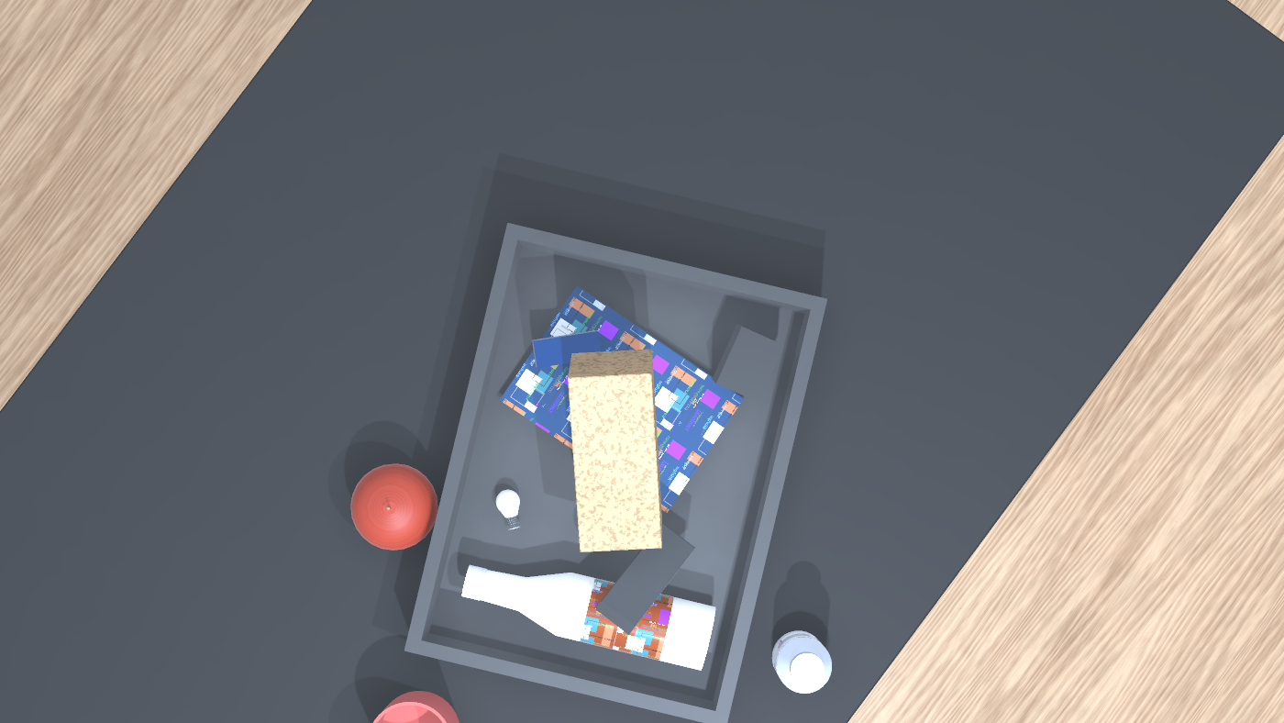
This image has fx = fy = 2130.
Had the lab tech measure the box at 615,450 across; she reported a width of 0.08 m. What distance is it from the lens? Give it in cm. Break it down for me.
Actual size ~ 8.0 cm, as given
Opposite edges: (573, 453), (657, 448)
Size in pixels = sqrt((657 - 573)**2 + (453 - 448)**2) = 84 px
Distance from the camera = focal length * actual size / size in pixels = 2130 * 8.0 / 84 = 202.9 cm
